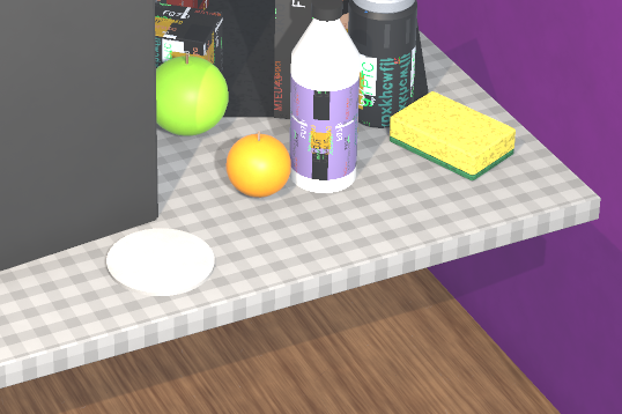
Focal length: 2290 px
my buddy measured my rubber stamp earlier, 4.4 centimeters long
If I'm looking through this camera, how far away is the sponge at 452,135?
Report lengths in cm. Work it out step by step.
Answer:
Physical size ≈ 11.5 cm
Opposite edges: (399, 111), (503, 159)
Size in the image = sqrt((503 - 399)^2 + (159 - 111)^2) = 115 px
Depth = focal length * physical size / size in the image = 2290 * 11.5 / 115 = 229.0 cm
